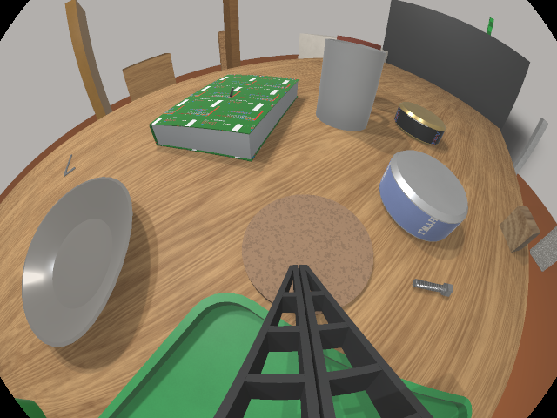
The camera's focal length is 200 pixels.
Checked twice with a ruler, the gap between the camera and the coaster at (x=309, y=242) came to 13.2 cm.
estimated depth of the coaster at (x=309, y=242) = 13.2 cm.
